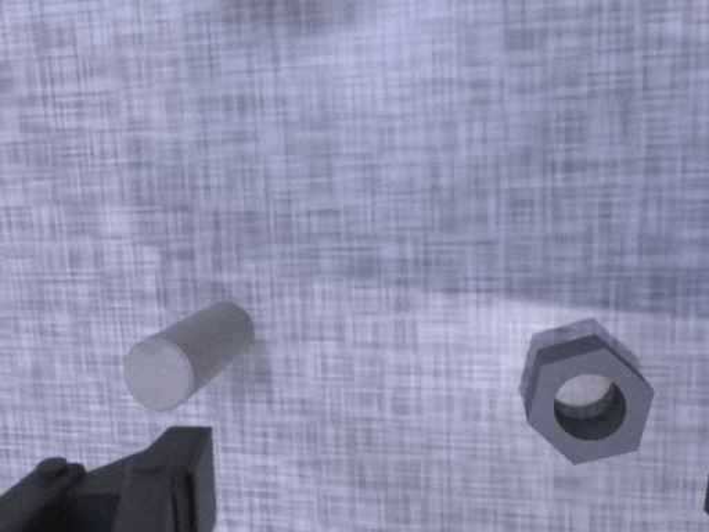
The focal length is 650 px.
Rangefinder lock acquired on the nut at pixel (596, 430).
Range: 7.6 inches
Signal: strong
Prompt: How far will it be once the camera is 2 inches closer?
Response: 5.6 inches

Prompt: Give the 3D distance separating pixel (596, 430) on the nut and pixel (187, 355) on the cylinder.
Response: 4.8 inches

